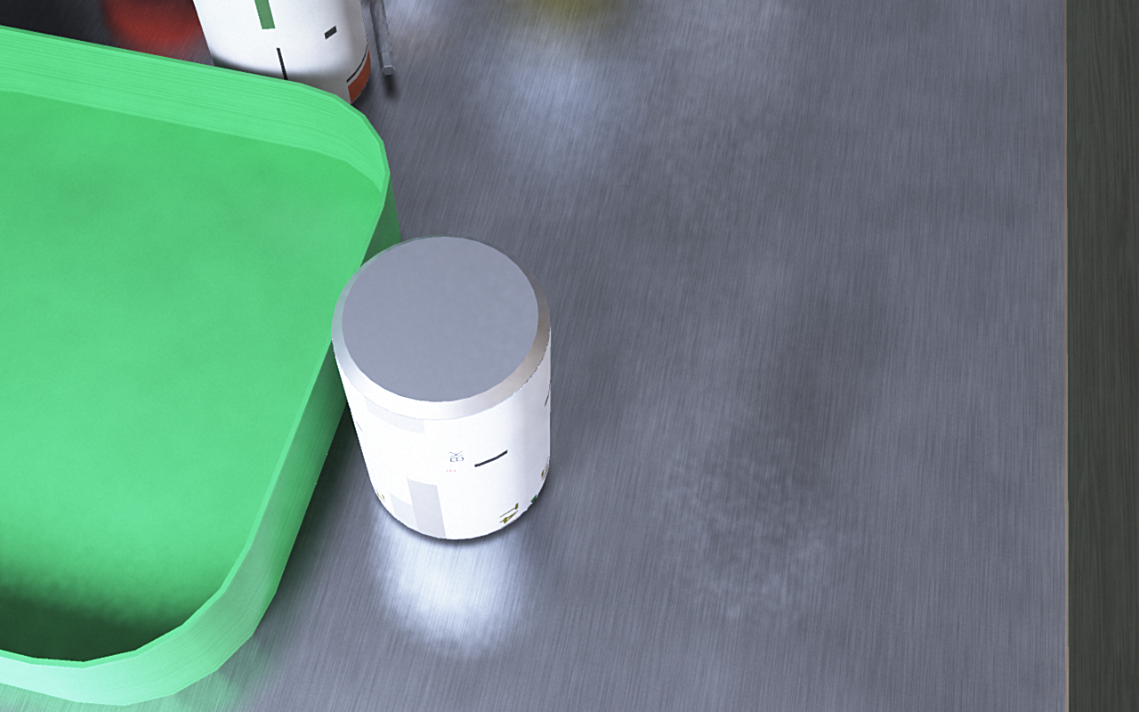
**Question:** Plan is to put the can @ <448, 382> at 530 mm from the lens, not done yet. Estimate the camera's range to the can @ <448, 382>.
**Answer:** roughly 405 mm

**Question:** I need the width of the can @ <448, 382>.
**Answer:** roughly 70 mm

